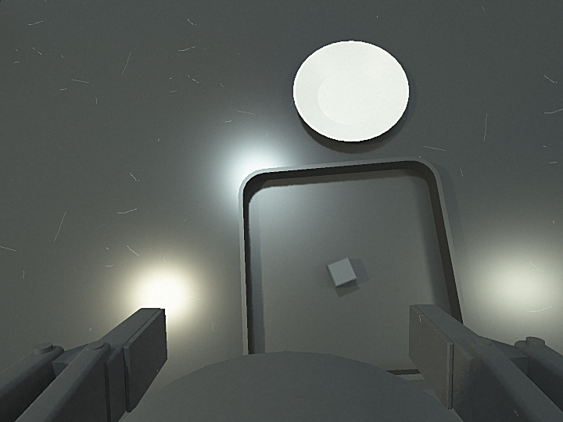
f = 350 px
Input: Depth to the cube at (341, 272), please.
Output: That's 41.6 centimetres.
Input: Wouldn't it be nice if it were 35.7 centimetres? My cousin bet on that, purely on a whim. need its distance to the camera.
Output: Close to 41.6 centimetres.
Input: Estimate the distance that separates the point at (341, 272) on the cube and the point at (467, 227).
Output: The distance is about 17.7 centimetres.
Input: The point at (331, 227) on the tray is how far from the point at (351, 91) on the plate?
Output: approx 20.3 centimetres
